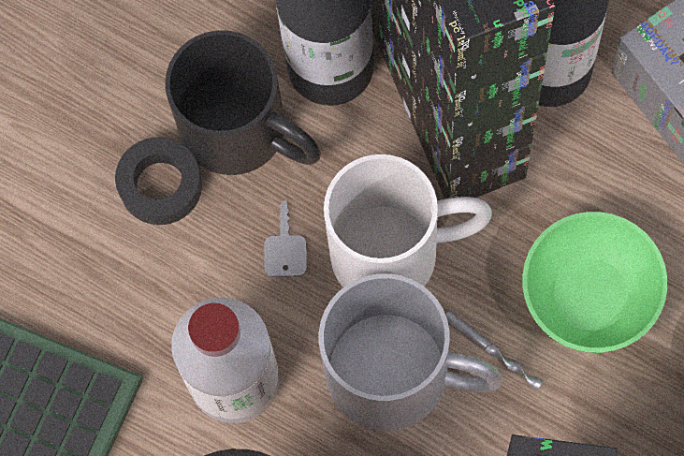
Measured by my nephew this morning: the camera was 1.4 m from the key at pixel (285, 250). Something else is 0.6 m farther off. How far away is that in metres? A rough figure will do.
2 m
